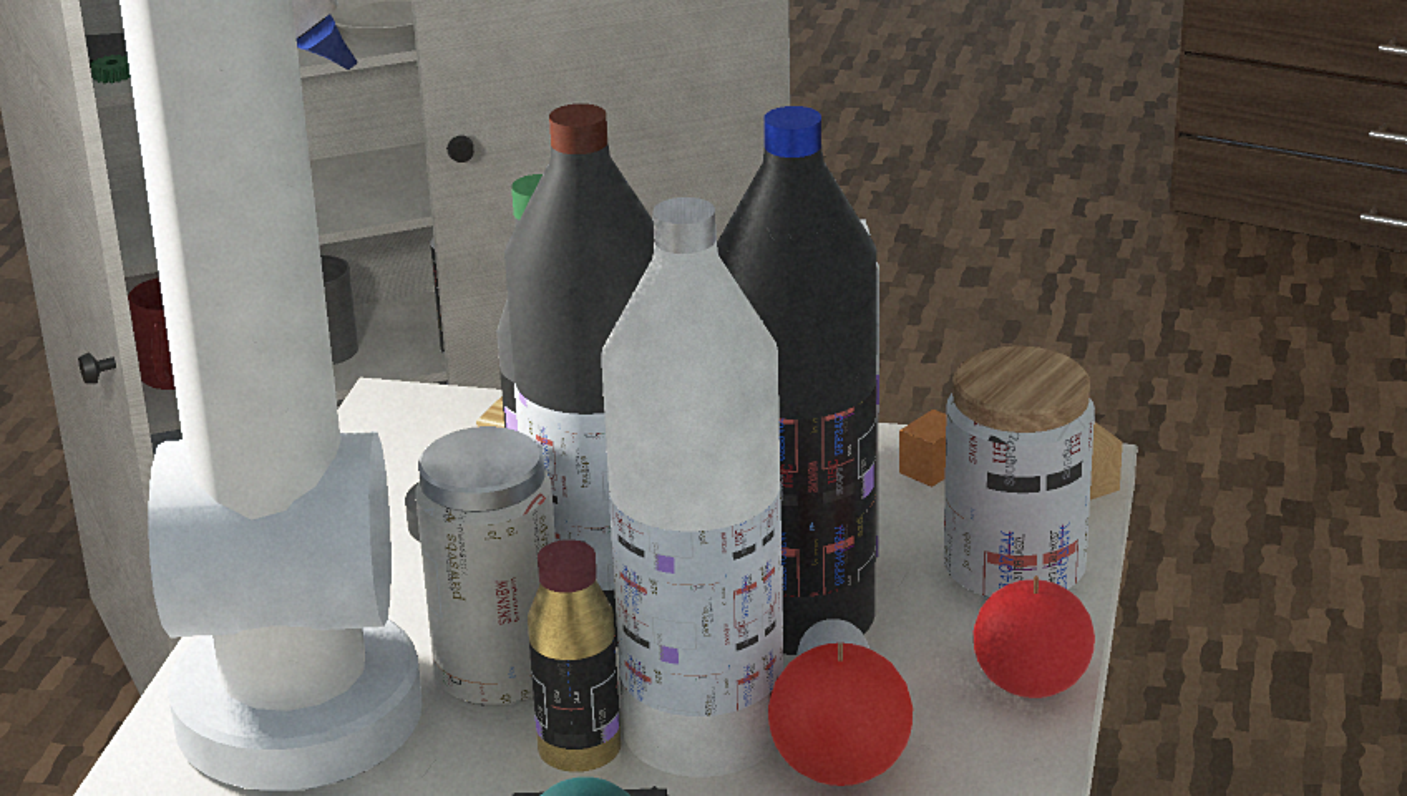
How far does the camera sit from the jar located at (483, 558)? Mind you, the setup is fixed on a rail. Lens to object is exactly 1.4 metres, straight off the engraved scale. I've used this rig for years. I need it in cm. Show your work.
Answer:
Depth = 140.0 cm (your figure)
So the depth is 140.0 cm.
